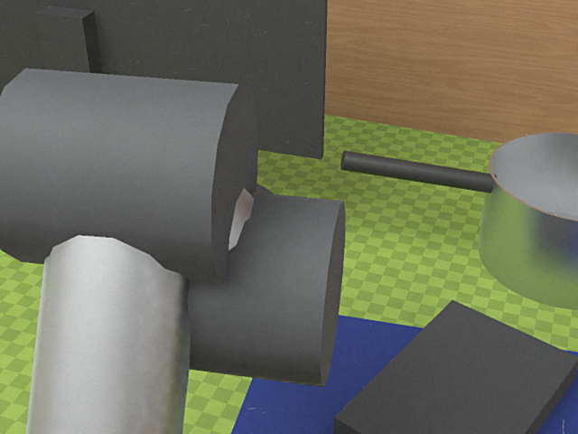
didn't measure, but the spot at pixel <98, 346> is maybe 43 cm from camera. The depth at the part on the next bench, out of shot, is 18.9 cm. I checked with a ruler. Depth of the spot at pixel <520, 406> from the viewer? The camera is 70.5 cm from the spot at pixel <520, 406>.
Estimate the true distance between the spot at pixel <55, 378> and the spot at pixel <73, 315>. 3.2 cm
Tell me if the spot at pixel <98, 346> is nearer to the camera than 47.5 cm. yes
